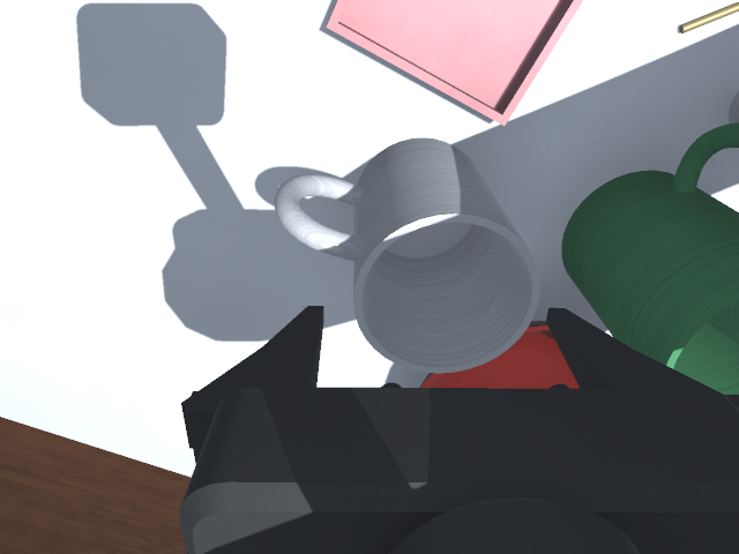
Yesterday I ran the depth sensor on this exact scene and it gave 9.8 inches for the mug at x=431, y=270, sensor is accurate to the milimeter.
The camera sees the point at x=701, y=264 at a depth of 7 inches.
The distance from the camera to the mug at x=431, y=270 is 9.8 inches.
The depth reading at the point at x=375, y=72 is 8.7 inches.
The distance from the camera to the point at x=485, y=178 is 9.7 inches.
